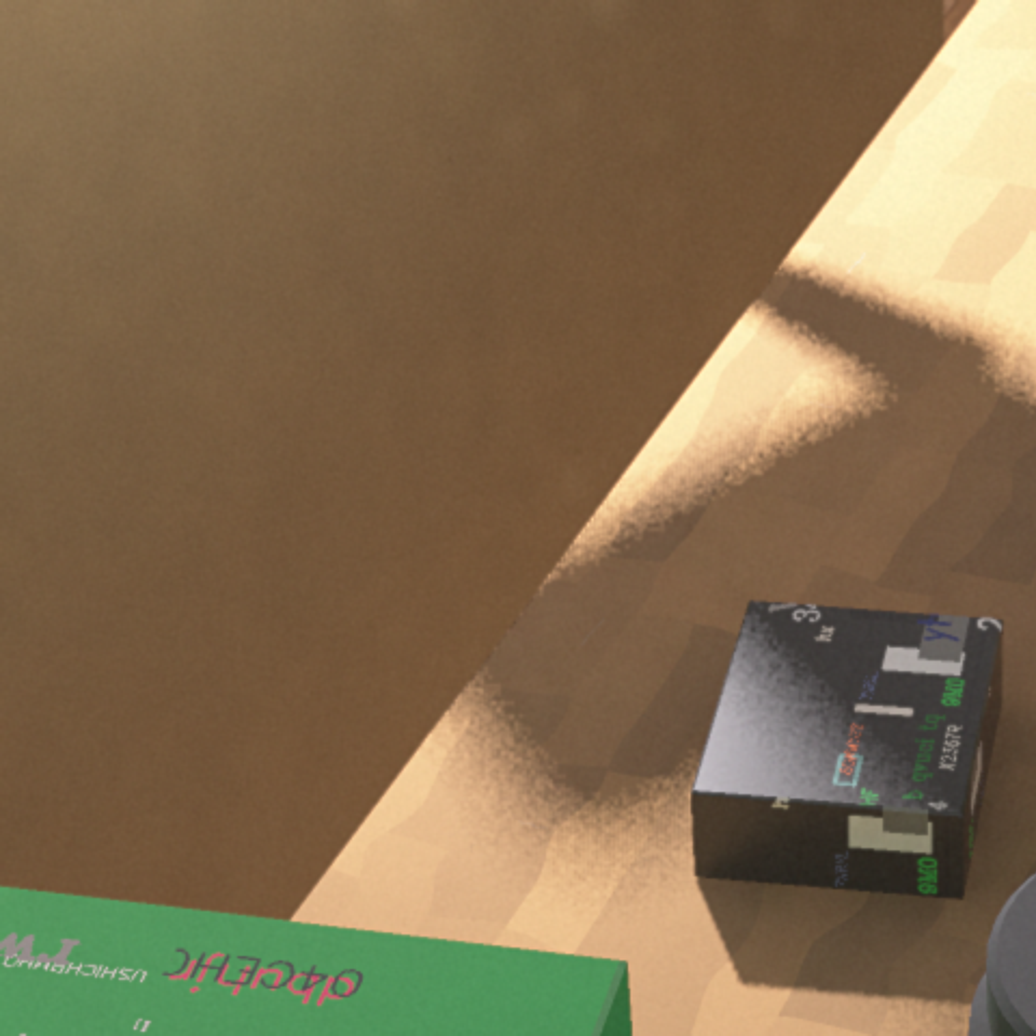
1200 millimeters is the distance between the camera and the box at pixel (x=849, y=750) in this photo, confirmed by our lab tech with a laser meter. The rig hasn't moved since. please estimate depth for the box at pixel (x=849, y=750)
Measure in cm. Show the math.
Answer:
Depth ≈ 120.0 cm (from the question)
No estimate is needed, so the answer is 120.0 cm.
